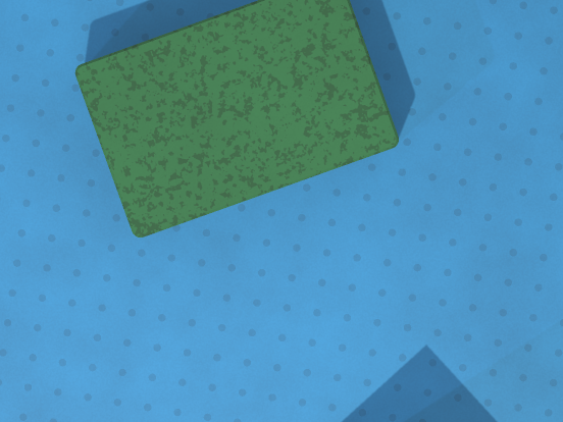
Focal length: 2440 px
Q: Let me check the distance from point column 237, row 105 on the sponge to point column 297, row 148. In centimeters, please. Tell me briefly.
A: My estimate is 2.9 centimeters.
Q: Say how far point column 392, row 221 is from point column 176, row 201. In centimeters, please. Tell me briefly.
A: My estimate is 8.9 centimeters.
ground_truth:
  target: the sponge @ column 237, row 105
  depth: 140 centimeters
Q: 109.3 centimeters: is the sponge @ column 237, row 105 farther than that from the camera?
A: yep
